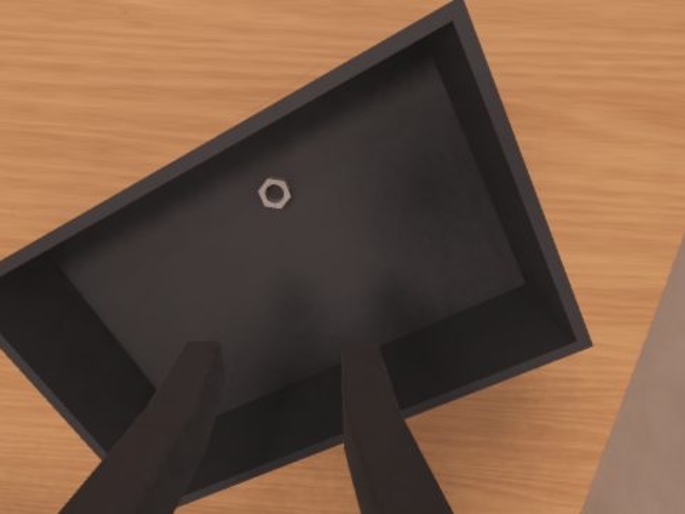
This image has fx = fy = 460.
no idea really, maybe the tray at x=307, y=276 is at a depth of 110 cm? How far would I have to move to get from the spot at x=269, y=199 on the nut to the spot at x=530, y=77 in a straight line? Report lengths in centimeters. The segment joining the spot at x=269, y=199 on the nut and the spot at x=530, y=77 has a length of 9.3 cm.
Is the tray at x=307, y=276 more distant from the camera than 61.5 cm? No
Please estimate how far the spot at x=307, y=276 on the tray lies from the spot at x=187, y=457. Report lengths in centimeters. As the crow flies, the spot at x=307, y=276 on the tray to the spot at x=187, y=457 is 9.9 cm.
